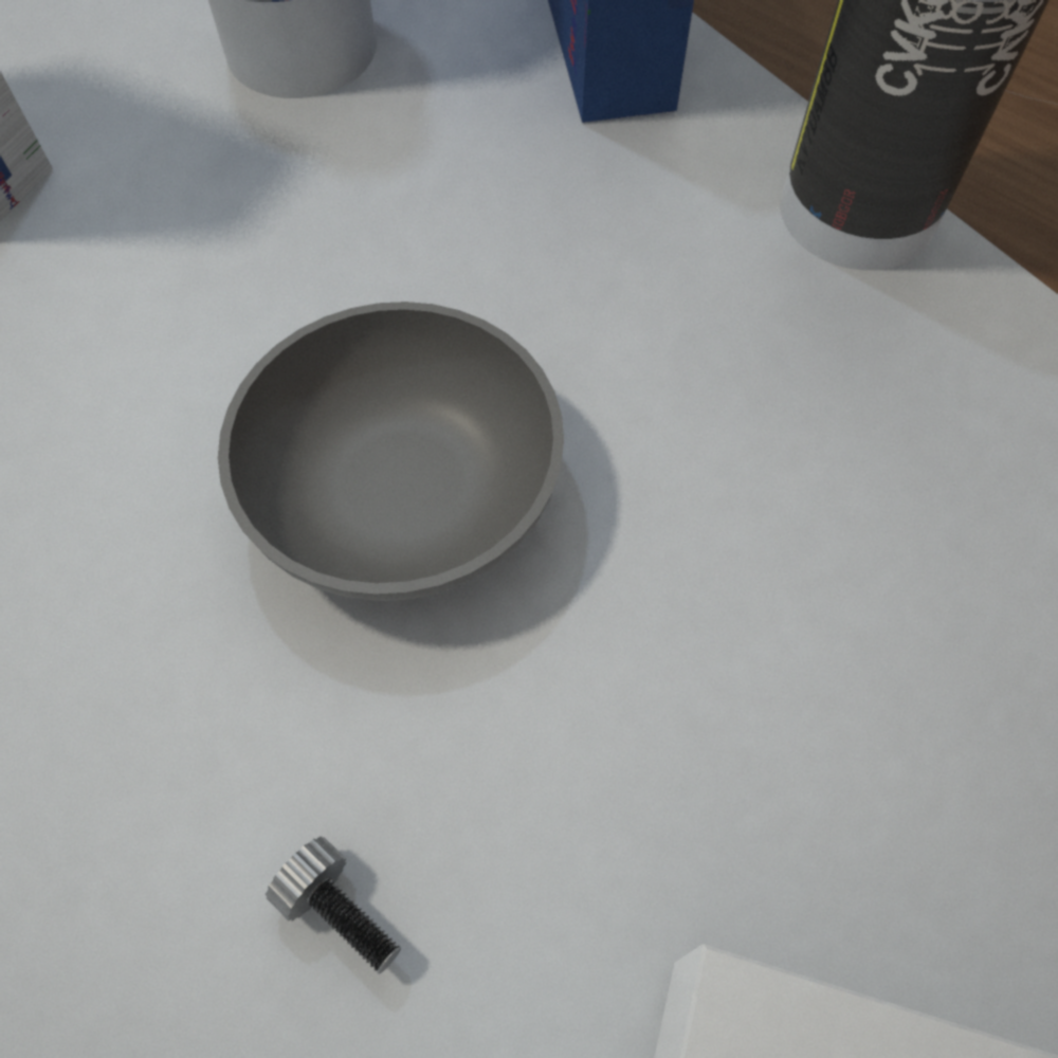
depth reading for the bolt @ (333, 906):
9.4 inches
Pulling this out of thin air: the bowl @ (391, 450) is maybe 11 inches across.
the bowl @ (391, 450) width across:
3.7 inches
